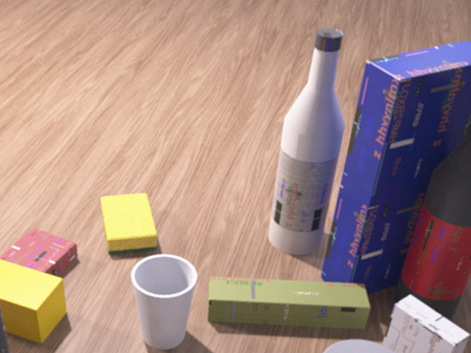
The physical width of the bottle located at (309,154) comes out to 7.3 cm.
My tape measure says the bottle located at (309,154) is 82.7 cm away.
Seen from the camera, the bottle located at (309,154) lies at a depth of 82.7 cm.
